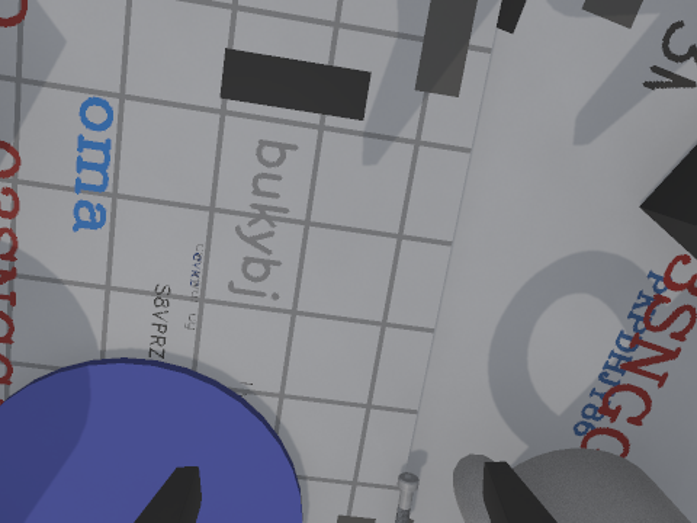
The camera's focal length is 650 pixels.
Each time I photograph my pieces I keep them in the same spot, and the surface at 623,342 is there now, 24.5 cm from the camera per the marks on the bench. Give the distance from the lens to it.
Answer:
24.5 cm
